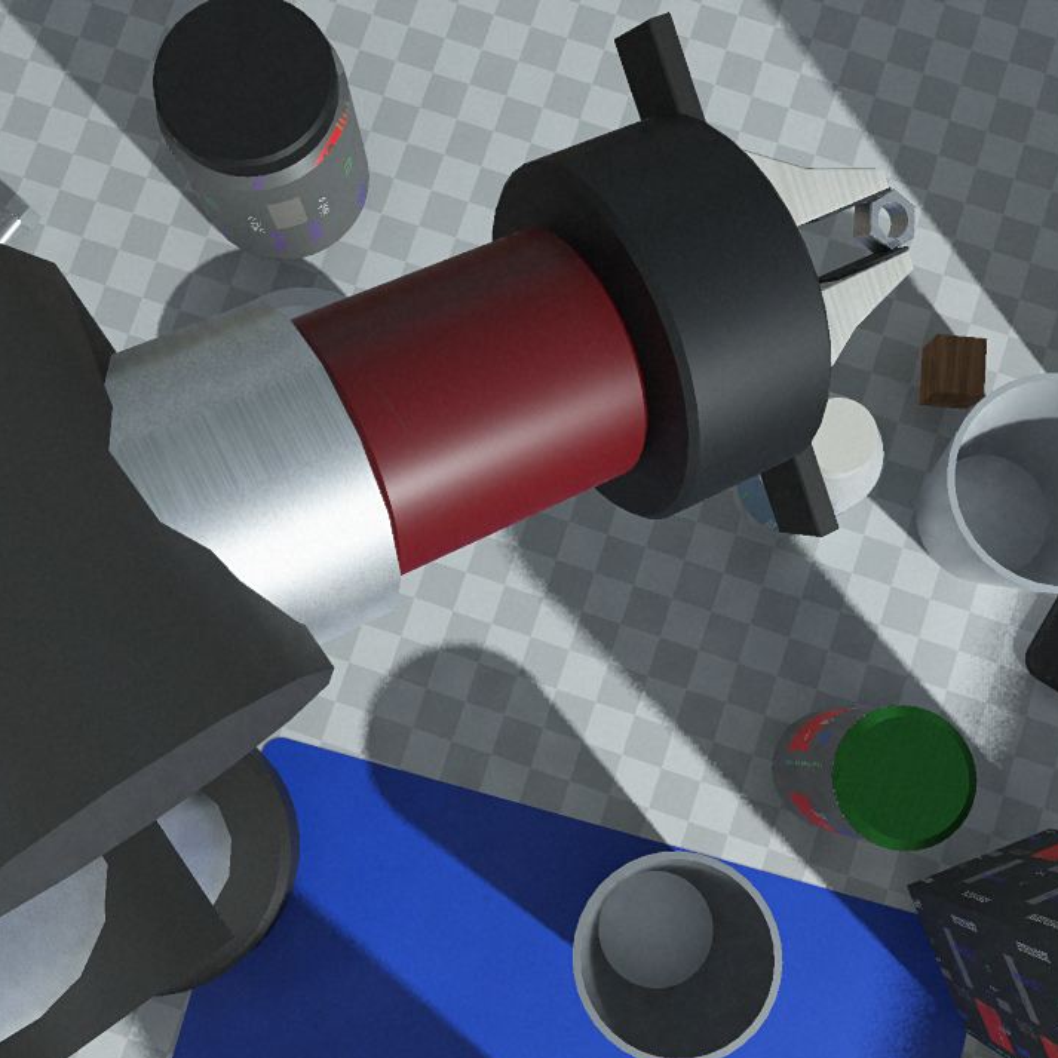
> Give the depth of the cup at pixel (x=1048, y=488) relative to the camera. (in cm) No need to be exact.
67 centimetres
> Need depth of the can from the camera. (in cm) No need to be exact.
53 centimetres
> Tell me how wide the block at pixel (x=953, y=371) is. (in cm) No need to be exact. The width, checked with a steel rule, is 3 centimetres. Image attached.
3 centimetres
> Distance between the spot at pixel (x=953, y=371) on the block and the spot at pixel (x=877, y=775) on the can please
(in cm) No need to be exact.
24 centimetres
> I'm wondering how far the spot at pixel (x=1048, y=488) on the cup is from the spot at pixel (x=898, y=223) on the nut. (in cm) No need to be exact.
39 centimetres
